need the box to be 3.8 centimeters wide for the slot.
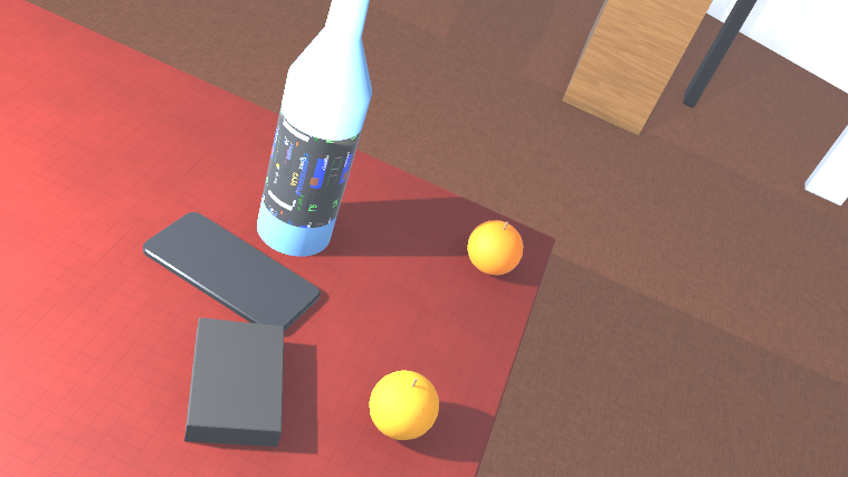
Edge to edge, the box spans 7.2 centimeters.
